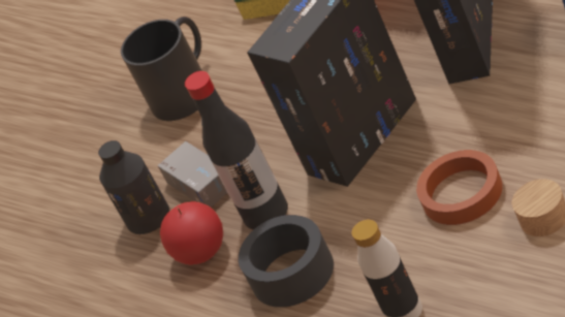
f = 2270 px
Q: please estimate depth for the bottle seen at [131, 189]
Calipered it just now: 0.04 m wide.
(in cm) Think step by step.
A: Real span ~ 4.0 cm, as given
Edge pixels: (109, 198), (151, 174)
Span in the image = sqrt((151 - 109)**2 + (198 - 174)**2) = 48 px
Depth = focal length * real span / span in the image = 2270 * 4.0 / 48 = 189.2 cm
